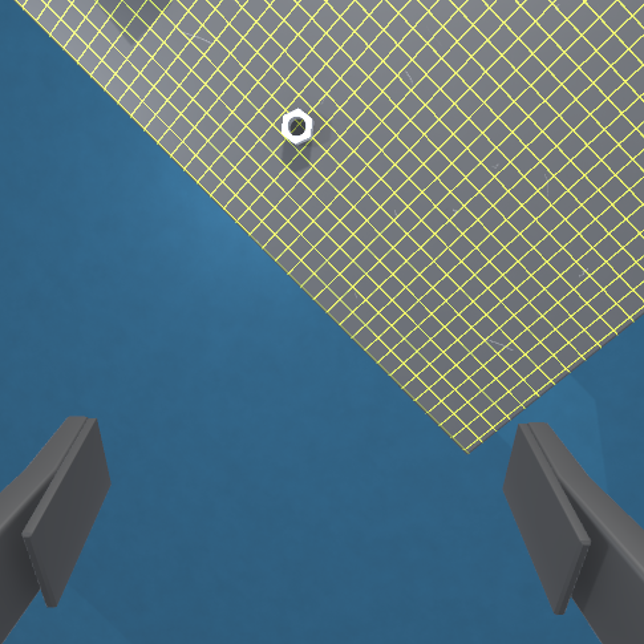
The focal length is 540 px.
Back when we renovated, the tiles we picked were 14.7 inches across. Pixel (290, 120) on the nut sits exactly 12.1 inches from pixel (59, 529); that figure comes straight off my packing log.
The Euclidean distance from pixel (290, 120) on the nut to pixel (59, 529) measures 12.1 inches.
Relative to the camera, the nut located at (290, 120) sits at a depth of 13.9 inches.
